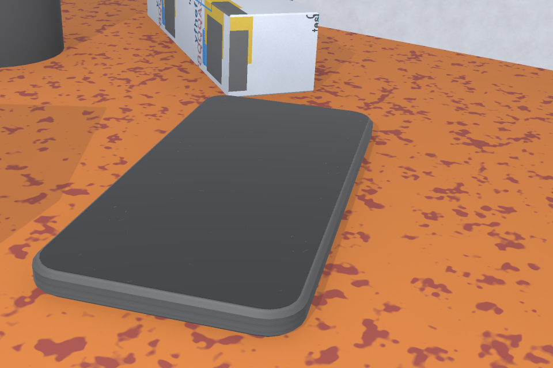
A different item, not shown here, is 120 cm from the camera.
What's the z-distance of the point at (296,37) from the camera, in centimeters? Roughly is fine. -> 34 cm or so.
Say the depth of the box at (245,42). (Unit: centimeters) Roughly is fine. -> Close to 33 cm.
